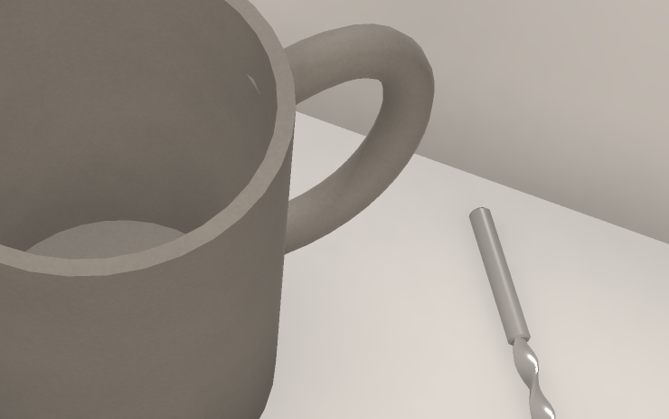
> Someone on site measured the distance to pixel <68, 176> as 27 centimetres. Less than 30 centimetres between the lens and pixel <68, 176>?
yep
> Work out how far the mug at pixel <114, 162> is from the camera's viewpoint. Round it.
around 27 centimetres
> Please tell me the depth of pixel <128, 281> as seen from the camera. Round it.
around 20 centimetres
